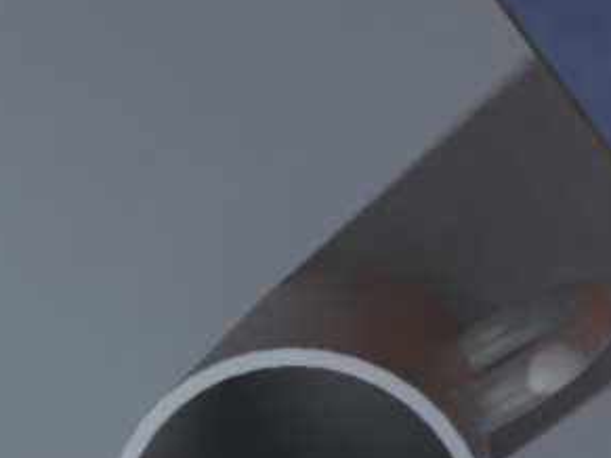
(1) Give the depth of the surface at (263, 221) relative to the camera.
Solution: It's roughly 32.9 centimetres from the lens.
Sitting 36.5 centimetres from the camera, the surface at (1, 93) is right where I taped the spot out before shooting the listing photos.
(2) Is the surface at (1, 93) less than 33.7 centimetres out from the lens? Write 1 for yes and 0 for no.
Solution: 0
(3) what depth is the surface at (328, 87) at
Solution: The camera is 35.3 centimetres from the surface at (328, 87).
